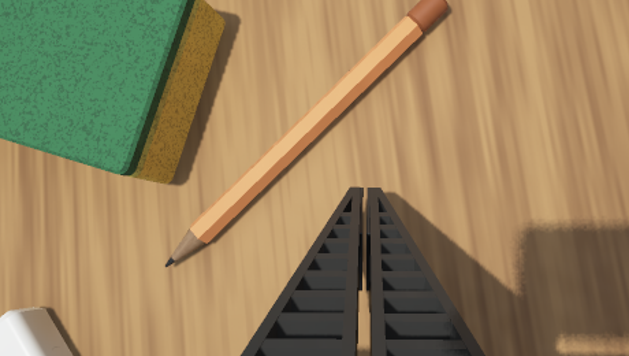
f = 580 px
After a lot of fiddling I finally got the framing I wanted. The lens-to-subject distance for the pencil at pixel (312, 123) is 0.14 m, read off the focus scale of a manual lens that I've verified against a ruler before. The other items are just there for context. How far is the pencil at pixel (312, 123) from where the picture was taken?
0.14 m
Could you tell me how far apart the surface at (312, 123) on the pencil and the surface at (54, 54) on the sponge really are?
around 0.062 m
